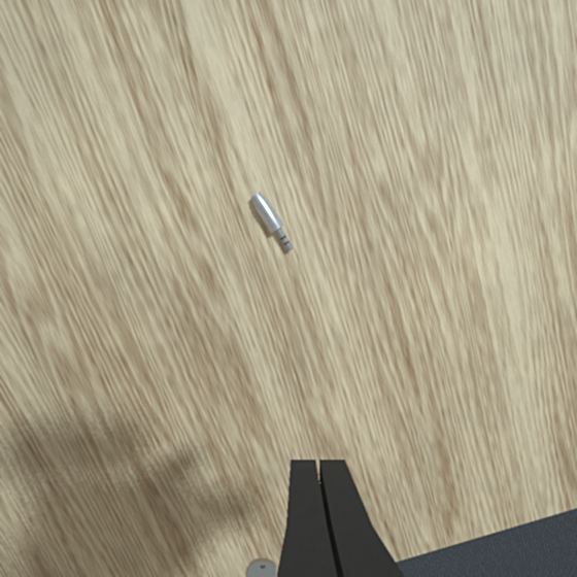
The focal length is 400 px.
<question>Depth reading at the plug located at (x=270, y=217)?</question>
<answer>about 217 mm</answer>
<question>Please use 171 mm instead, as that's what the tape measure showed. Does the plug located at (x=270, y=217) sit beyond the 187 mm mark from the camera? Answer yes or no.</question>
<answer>no</answer>
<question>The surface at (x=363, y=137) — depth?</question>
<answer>about 172 mm</answer>
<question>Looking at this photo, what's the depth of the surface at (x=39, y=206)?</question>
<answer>about 172 mm</answer>
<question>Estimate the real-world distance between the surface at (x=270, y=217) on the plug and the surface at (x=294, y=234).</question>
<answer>about 15 mm</answer>
